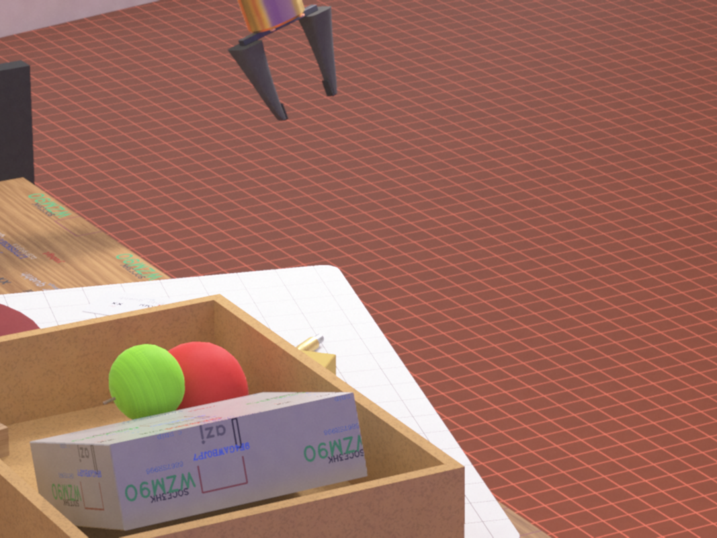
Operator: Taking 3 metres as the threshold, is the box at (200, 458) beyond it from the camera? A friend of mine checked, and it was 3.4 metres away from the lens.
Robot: Yep.
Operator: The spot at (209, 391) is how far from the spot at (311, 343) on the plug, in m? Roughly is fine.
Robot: 0.3
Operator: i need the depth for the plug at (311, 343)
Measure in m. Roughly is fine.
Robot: 4
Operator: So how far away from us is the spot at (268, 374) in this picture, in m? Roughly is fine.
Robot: 3.8
